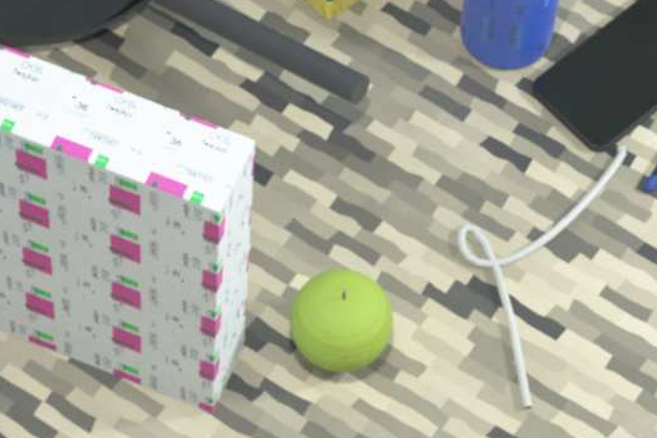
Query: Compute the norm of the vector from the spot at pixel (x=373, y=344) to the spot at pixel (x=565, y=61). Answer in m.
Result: 0.3 m
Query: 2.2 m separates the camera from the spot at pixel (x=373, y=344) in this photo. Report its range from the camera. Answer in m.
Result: 2.2 m
